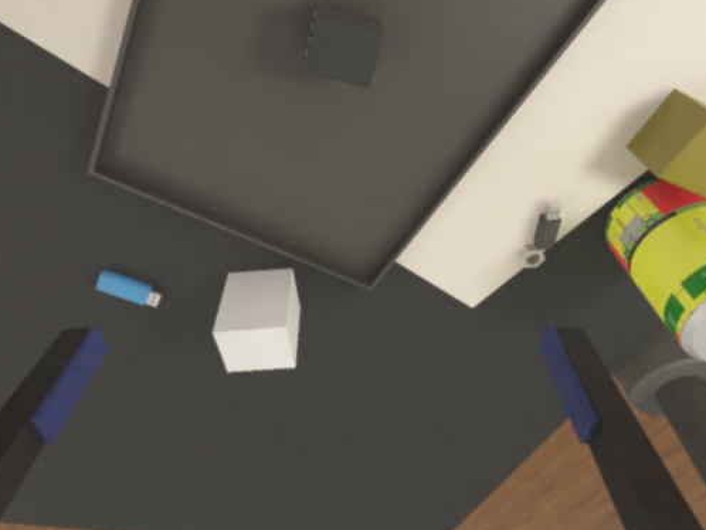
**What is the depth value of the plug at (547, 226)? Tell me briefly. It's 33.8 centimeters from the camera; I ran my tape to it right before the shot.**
33.8 centimeters.

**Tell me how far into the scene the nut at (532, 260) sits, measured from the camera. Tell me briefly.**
36.9 centimeters.

